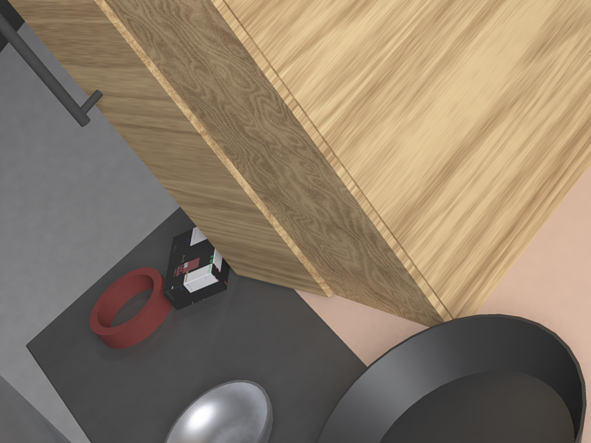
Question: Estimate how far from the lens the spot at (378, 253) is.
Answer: around 111.1 cm

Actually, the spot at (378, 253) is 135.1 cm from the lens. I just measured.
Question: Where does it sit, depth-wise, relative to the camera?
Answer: 135.1 cm

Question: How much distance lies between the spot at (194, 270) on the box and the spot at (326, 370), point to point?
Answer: around 30 cm

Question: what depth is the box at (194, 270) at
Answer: around 169.6 cm

